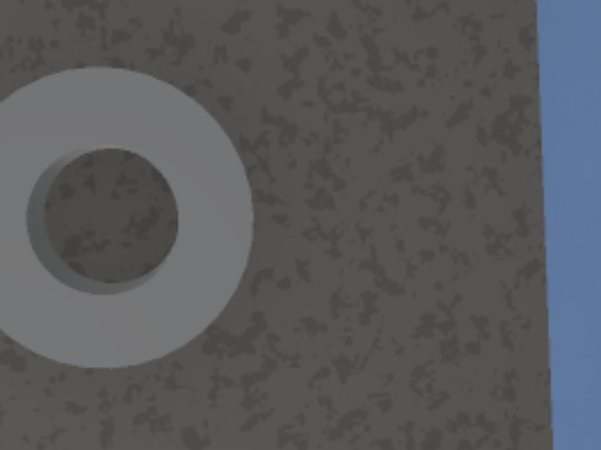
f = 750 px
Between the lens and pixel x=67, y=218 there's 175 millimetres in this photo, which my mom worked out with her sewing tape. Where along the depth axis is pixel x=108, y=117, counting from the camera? 157 millimetres
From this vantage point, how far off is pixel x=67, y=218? 175 millimetres
